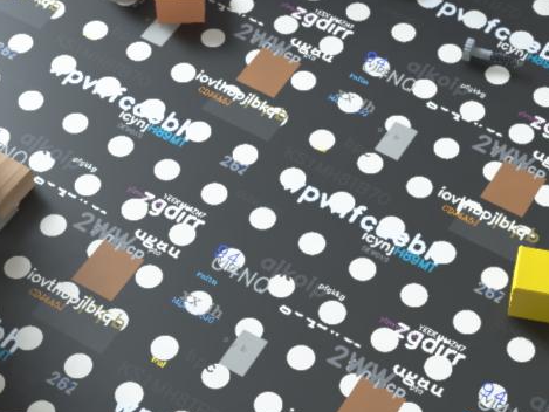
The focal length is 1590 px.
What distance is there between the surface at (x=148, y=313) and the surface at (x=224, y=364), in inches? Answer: 2.2 inches.
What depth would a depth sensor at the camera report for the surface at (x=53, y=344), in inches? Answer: 35.5 inches.
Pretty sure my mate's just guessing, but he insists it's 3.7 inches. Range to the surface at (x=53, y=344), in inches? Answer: 35.5 inches.
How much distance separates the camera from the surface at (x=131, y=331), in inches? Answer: 35.7 inches.
